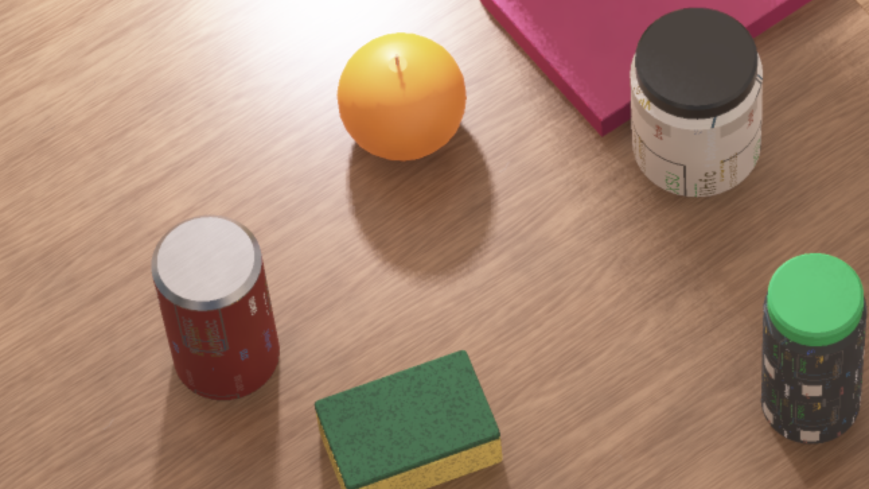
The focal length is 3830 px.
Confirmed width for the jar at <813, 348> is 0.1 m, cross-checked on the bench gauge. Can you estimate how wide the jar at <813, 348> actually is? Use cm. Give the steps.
True size = 10.0 cm (as stated)
There's nothing to calculate: the width is 10.0 cm.
